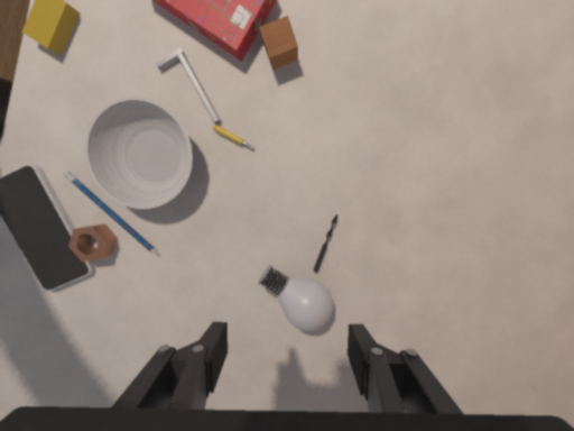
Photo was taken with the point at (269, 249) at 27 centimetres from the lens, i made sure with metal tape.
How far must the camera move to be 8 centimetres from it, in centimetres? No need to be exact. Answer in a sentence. That would be 19 centimetres.
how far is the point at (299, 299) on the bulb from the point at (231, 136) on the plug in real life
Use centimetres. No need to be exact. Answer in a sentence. The direct distance between the point at (231, 136) on the plug and the point at (299, 299) on the bulb works out to 17 centimetres.
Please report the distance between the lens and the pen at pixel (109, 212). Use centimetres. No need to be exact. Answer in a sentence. The distance from the camera to the pen at pixel (109, 212) is 26 centimetres.
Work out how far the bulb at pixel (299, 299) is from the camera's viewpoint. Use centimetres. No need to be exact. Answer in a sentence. The distance between the lens and the bulb at pixel (299, 299) is 23 centimetres.
